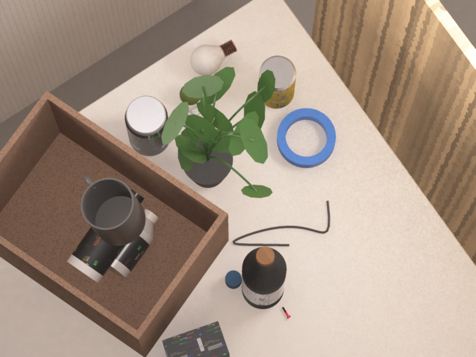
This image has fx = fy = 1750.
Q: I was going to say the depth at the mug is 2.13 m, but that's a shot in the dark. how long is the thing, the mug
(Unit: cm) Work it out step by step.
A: Depth ≈ 298.5 cm
Edge pixels: (86, 174), (133, 240)
Apparent size = √((133 - 86)² + (240 - 174)²) = 81 px
Real size = depth × apparent size / focal length = 298.5 × 81 / 1750 = 13.8 cm
